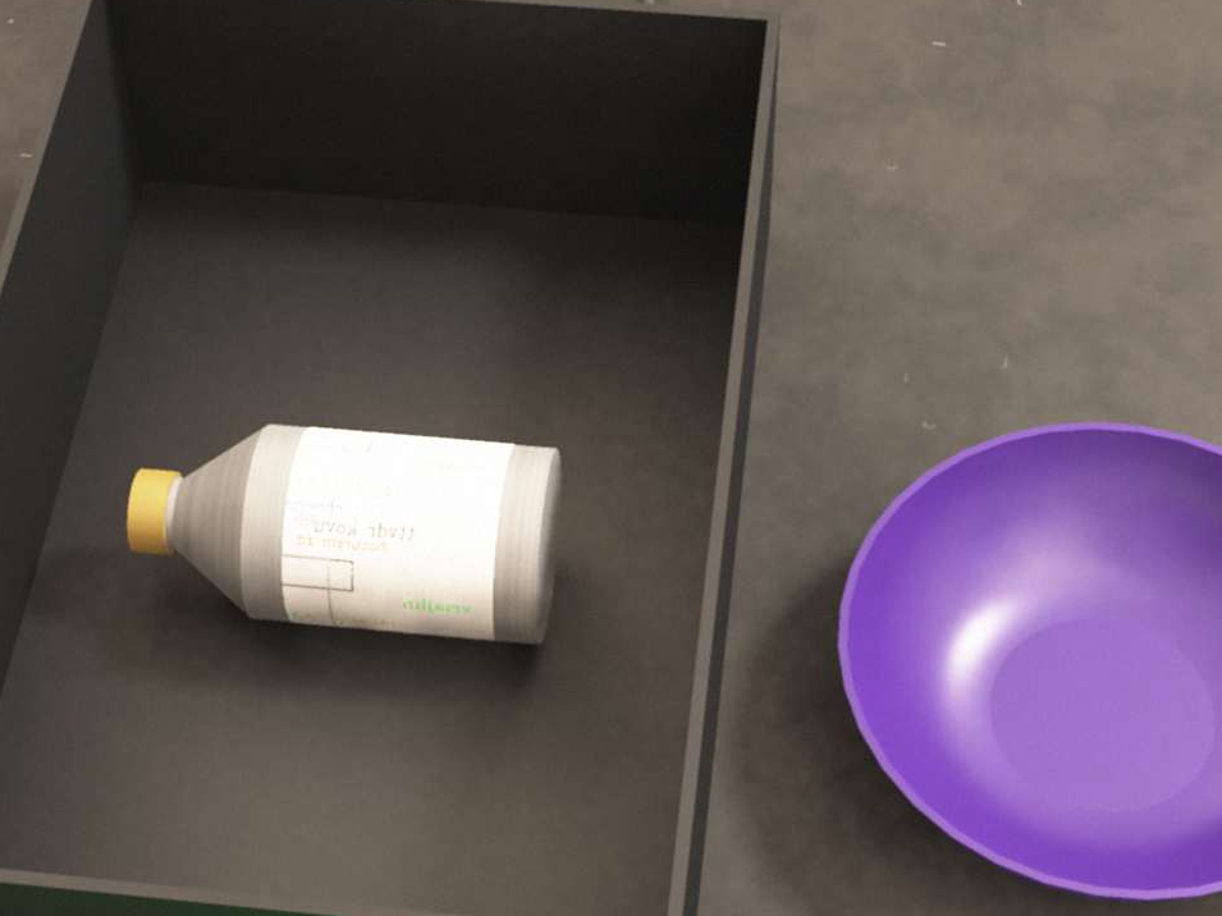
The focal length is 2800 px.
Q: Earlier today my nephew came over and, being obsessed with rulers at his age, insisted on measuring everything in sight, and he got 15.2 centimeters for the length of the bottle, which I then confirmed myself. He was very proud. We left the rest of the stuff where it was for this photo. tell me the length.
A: 15.2 centimeters
